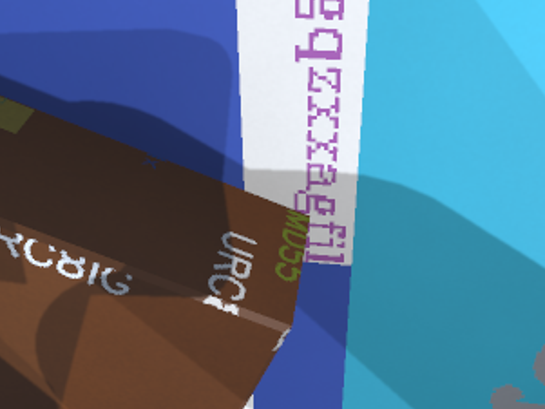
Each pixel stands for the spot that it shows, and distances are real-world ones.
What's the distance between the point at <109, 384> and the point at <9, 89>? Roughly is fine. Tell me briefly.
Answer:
5 centimeters or so.
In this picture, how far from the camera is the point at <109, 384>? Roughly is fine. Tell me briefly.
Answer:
11 centimeters, roughly.
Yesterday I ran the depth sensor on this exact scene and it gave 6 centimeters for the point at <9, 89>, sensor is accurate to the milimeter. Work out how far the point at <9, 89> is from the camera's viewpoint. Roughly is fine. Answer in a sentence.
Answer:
The depth is 6 centimeters.
